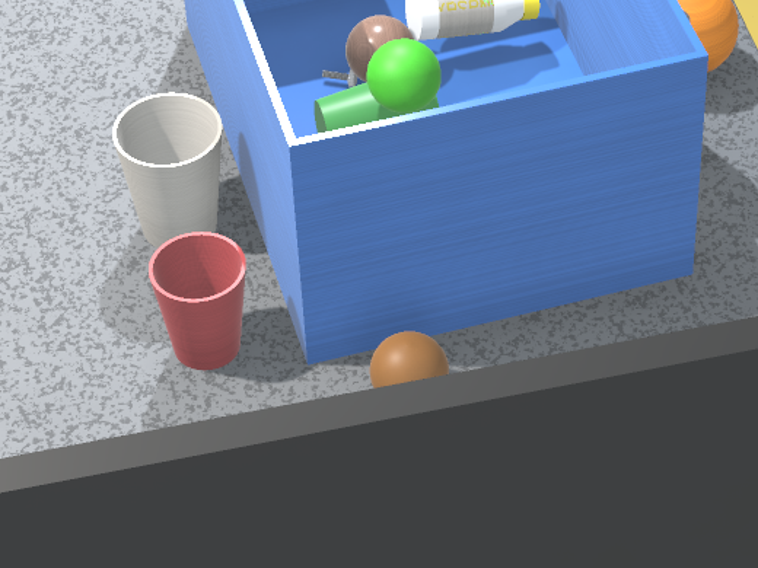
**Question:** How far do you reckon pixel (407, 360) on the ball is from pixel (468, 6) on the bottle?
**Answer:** ~1.2 feet

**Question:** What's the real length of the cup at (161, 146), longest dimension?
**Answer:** ~0.3 feet

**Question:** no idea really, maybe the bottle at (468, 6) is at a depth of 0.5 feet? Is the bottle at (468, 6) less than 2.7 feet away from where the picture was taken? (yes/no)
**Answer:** No

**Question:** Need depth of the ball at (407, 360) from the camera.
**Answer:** ~5.9 feet

